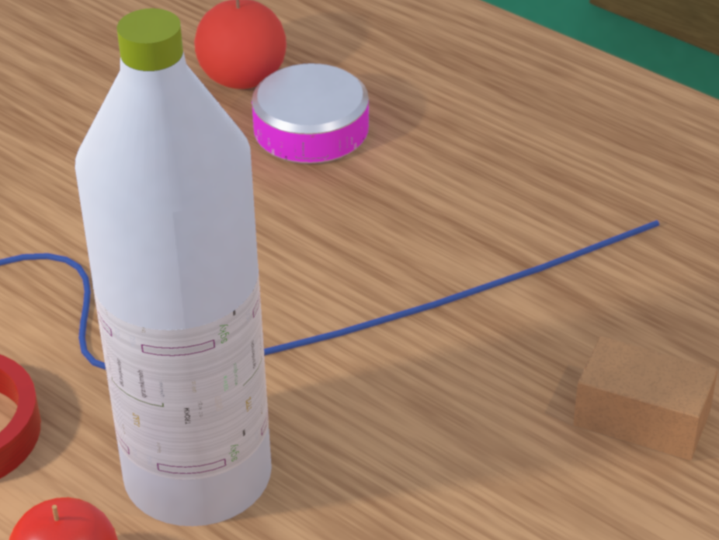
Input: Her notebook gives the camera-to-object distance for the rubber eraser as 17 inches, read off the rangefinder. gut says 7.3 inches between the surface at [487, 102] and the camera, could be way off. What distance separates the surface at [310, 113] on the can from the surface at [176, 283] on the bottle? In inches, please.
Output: I get 15.2 inches.
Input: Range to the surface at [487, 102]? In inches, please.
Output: It's about 50.1 inches away.
